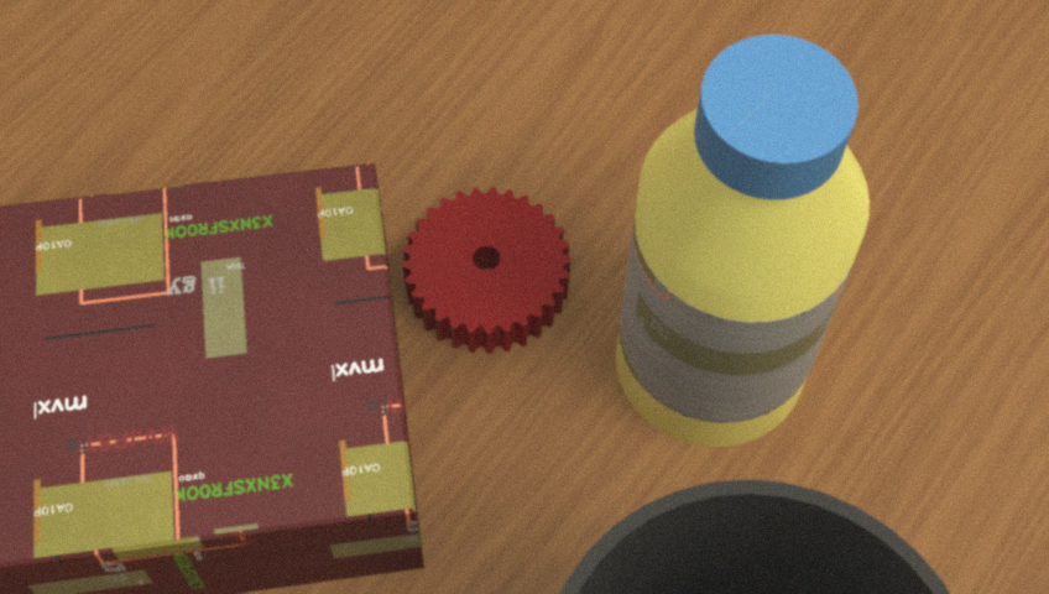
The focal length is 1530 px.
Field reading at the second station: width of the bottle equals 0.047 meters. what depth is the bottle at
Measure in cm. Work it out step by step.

True size = 4.7 cm (given)
Edge pixels: (636, 199), (845, 279)
Size in pixels = √((845 - 636)² + (279 - 199)²) = 224 px
Depth = focal length × true size / size in pixels = 1530 × 4.7 / 224 = 32.1 cm
